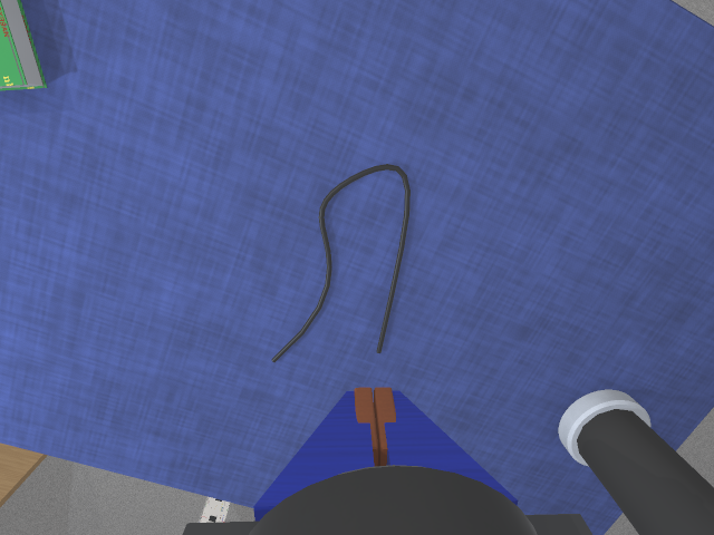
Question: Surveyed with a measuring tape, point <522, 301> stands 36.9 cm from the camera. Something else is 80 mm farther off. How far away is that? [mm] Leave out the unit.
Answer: 449

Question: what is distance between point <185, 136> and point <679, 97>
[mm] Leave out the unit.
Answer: 405

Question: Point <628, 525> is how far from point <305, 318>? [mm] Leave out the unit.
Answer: 2336

